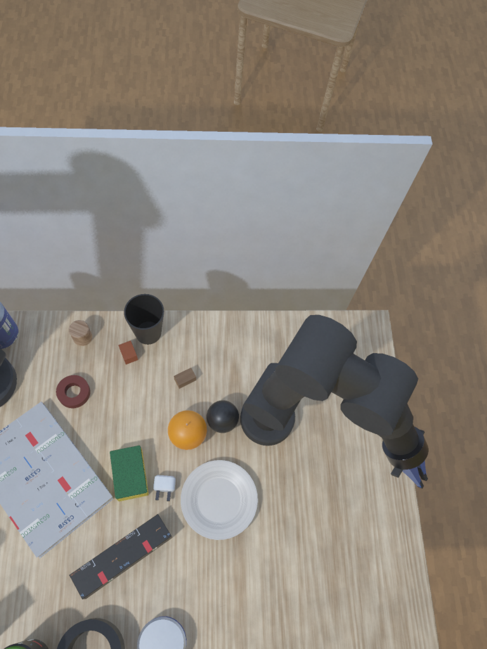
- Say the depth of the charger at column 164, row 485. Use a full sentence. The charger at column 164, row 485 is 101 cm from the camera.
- The scene depth at the charger at column 164, row 485 is 101 cm.
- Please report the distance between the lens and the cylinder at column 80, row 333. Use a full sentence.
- The cylinder at column 80, row 333 is at a depth of 109.5 cm.
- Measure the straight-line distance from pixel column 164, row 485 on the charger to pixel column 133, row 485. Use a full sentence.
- Measured point to point, pixel column 164, row 485 on the charger and pixel column 133, row 485 are 5.3 cm apart.
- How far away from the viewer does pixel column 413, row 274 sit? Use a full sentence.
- Measured from the camera, pixel column 413, row 274 is 200.2 cm away.
